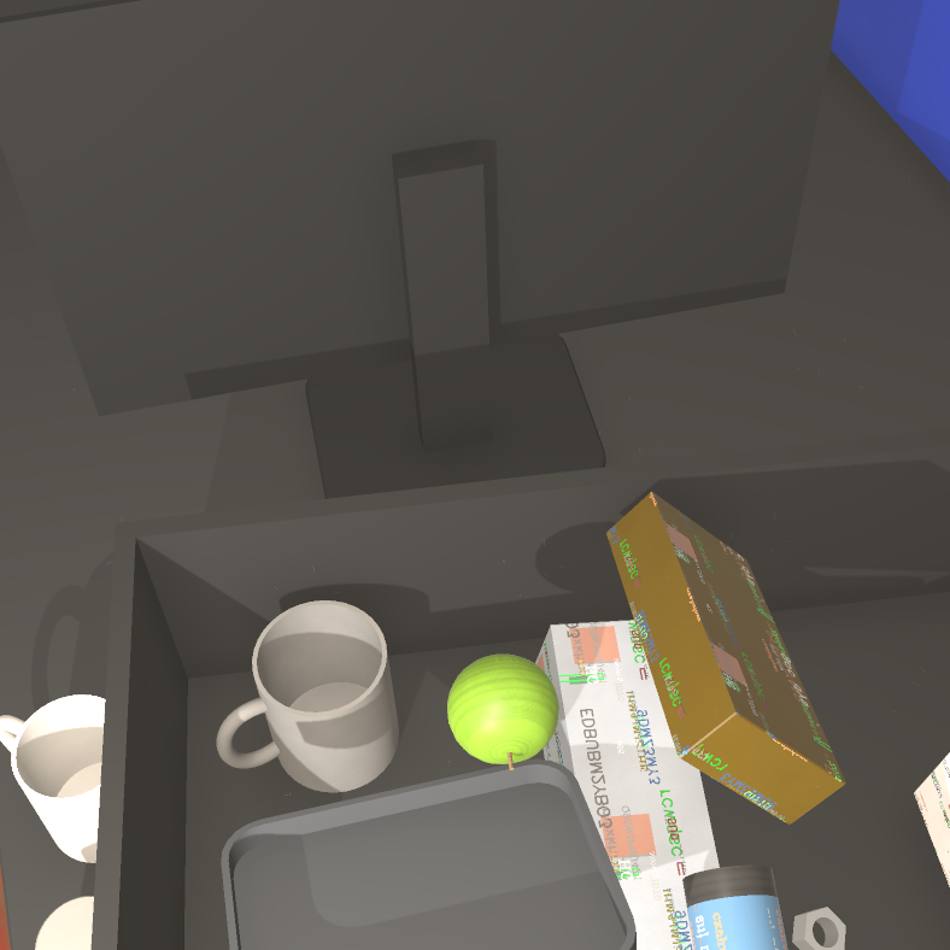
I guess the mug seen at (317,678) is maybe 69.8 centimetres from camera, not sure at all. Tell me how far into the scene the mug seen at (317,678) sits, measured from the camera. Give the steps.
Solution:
True span ≈ 9.5 cm
Endpoints: (253, 675), (396, 715)
Span in pixels = √((396 − 253)² + (715 − 675)²) = 148 px
Focal length ≈ 1390 px
Distance = focal length × true span / span in pixels = 1390 × 9.5 / 148 = 89.2 cm
